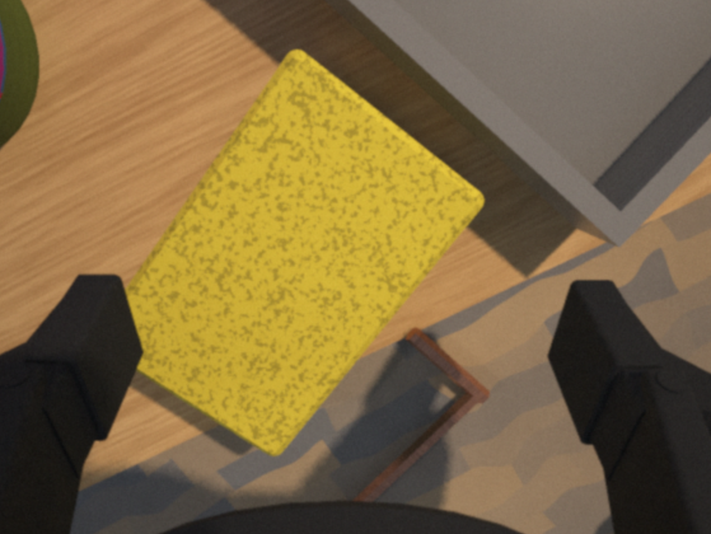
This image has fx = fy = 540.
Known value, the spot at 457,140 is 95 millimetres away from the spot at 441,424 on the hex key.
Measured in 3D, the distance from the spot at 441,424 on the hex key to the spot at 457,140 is 95 millimetres.
